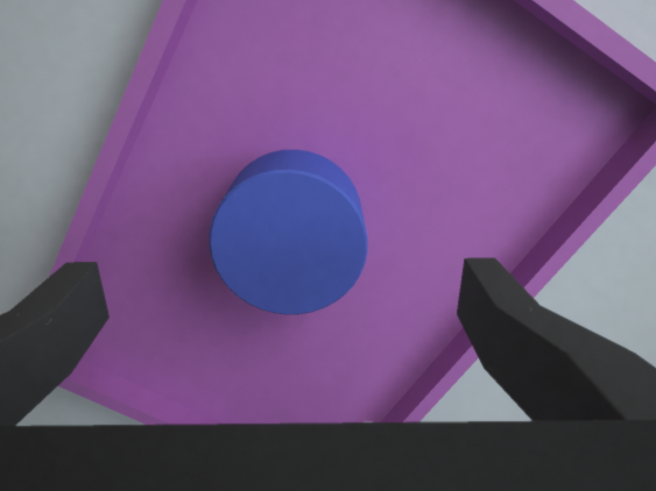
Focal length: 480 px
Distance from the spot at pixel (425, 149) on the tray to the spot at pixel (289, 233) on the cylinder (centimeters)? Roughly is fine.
About 7 centimetres
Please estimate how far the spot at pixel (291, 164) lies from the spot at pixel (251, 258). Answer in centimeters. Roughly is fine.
About 4 centimetres
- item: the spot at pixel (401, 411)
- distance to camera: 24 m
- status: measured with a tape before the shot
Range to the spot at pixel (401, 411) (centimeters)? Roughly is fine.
24 m can't be right. It looks like about 24 centimetres.
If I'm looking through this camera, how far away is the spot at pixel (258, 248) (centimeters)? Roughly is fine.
About 17 centimetres
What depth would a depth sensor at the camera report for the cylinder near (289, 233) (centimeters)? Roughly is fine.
About 17 centimetres
